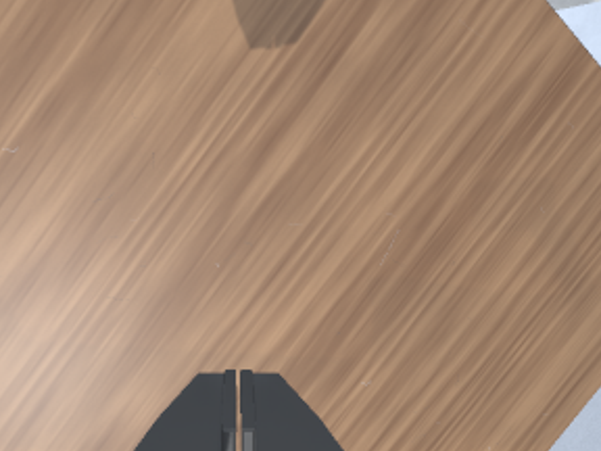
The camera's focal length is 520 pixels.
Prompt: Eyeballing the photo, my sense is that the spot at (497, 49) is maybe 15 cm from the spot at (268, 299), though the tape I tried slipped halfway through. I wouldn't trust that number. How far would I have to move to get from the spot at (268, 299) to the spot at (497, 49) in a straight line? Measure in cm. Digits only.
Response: 15.9

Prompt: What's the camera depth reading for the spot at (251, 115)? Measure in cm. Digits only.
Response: 22.3

